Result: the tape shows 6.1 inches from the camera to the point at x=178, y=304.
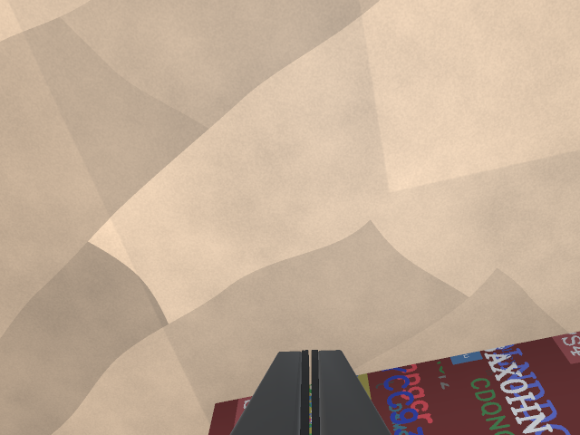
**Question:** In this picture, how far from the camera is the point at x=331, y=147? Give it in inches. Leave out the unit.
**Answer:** 5.2

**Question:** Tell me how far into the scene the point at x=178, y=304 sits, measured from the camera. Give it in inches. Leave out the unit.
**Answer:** 6.1

